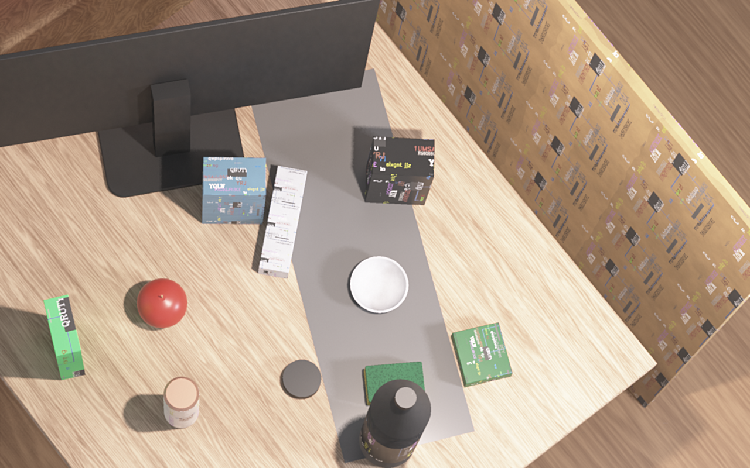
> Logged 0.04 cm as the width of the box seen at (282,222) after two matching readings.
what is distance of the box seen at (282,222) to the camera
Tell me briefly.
3.67 m, roughly.
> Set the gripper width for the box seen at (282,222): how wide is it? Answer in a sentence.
It looks closer to 0.04 m, so I'd double-check that 0.04 cm.
